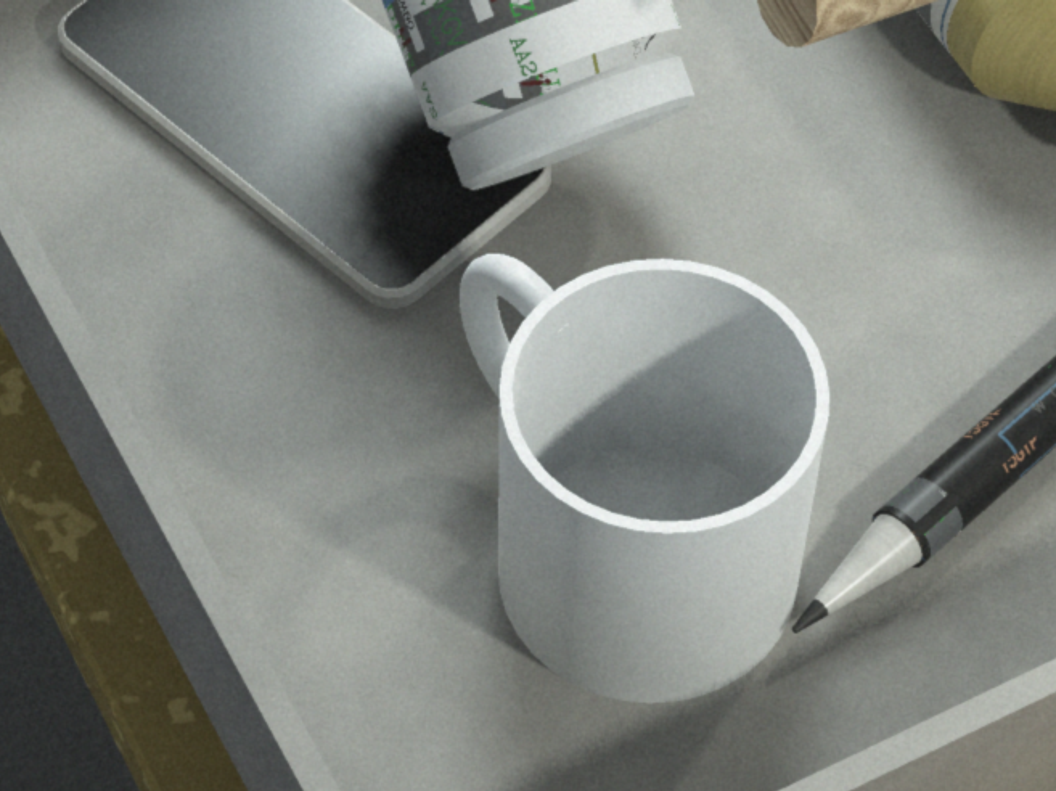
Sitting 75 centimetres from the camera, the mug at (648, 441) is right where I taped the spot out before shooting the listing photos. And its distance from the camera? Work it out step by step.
Depth ≈ 75.0 cm (given)
So the depth is 75.0 cm.
